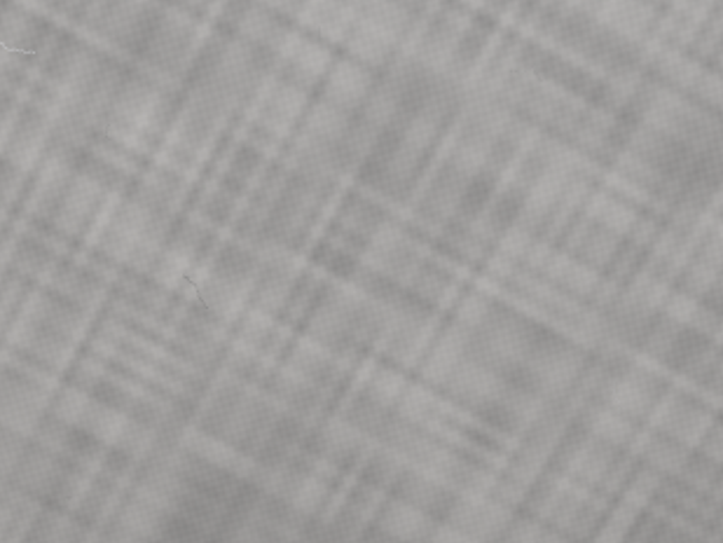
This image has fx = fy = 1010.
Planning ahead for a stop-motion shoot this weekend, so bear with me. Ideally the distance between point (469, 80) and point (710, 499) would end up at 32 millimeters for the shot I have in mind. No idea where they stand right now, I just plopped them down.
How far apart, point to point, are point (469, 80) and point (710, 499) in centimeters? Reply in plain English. It comes to 11.5 centimeters.
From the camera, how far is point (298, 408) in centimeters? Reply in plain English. Roughly 23.7 centimeters from the viewpoint.
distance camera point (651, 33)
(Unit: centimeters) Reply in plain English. 24.7 centimeters or so.
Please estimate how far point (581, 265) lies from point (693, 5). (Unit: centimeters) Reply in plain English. They're about 6 centimeters apart.
